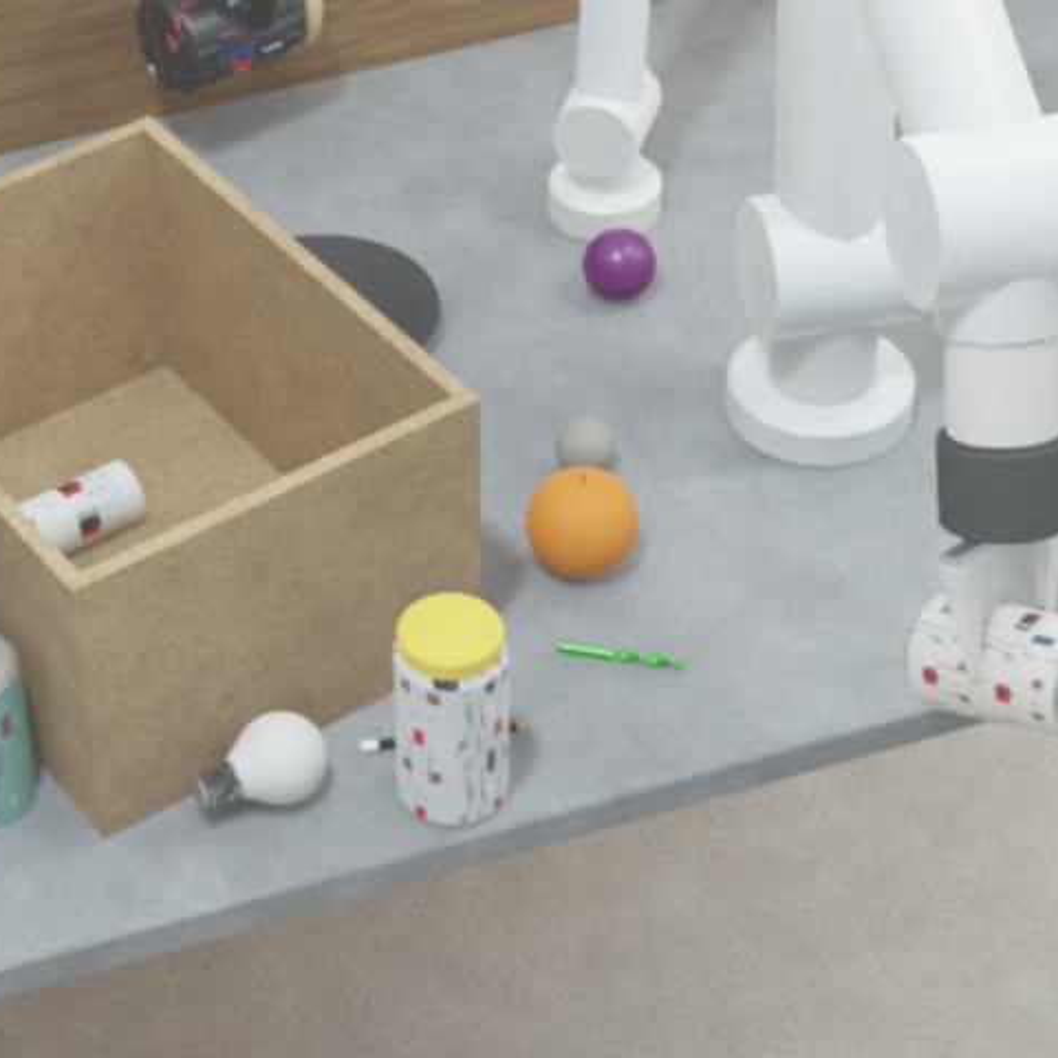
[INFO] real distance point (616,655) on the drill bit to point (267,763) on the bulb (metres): 0.27
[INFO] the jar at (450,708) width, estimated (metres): 0.07
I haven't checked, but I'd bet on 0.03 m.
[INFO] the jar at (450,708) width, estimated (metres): 0.07
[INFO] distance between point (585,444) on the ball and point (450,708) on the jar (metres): 0.36
